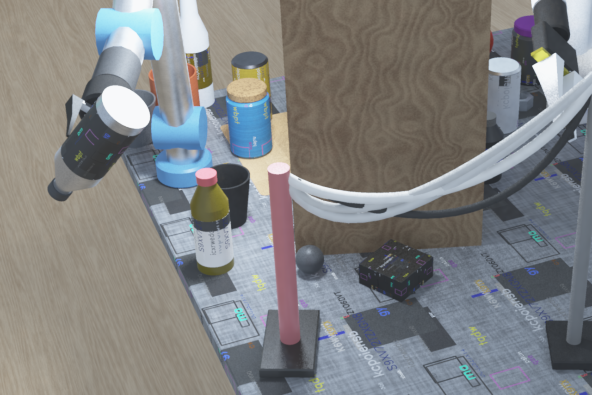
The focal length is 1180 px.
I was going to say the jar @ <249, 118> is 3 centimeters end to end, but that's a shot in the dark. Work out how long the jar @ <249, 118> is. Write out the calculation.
Distance ~ 201.1 cm
Opposite edges: (245, 78), (252, 157)
Size in the image = sqrt((252 - 245)**2 + (157 - 78)**2) = 79 px
Actual size = distance * size in the image / focal length = 201.1 * 79 / 1180 = 13.5 cm
